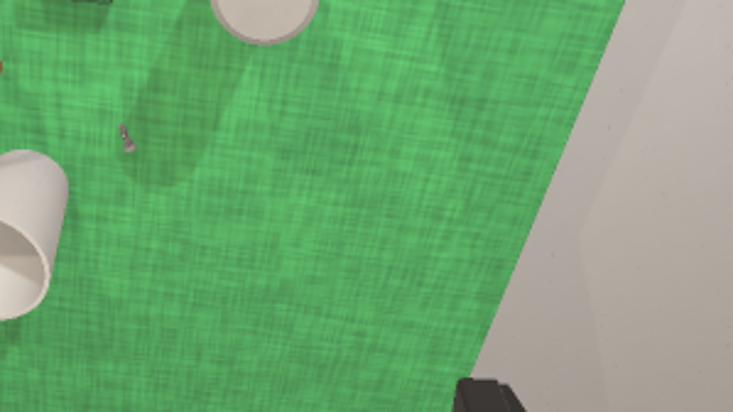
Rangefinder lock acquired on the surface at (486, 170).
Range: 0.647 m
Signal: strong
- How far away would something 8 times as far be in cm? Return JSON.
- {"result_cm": 517.6}
